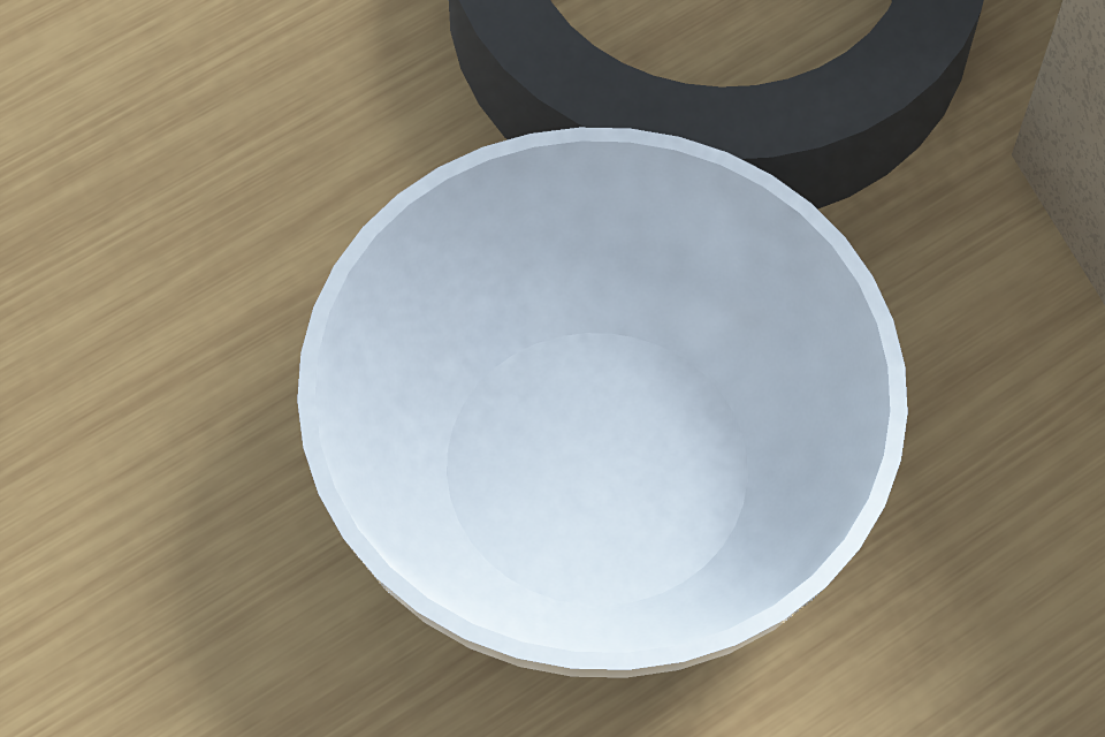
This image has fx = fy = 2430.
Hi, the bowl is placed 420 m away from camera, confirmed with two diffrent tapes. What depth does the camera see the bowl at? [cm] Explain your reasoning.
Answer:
420 m can't be right, so I'll go by the picture.
Real size ≈ 10.5 cm
Opposite edges: (397, 195), (805, 603)
Size in the image = √((805 − 397)² + (603 − 195)²) = 577 px
Depth = focal length × real size / size in the image = 2430 × 10.5 / 577 = 44.2 cm
